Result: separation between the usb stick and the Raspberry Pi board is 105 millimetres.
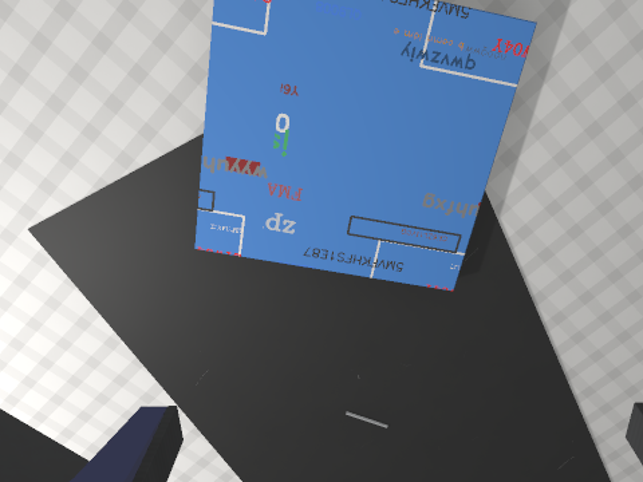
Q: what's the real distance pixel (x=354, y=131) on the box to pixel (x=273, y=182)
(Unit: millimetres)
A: 72mm
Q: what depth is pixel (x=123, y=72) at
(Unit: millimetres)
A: 394mm
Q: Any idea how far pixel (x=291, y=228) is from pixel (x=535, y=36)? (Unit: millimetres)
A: 229mm
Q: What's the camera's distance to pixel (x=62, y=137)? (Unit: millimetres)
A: 417mm
